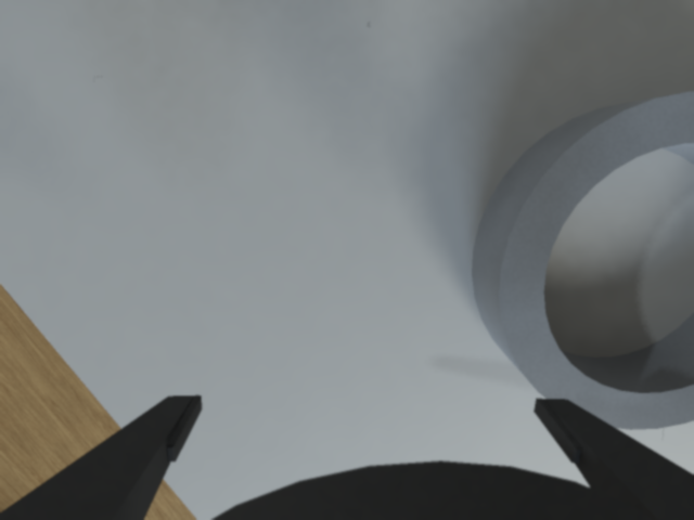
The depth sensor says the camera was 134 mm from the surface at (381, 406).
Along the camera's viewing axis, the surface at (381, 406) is 134 mm out.
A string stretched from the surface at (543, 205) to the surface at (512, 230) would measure 9 mm.
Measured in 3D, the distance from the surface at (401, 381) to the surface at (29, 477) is 1255 mm.
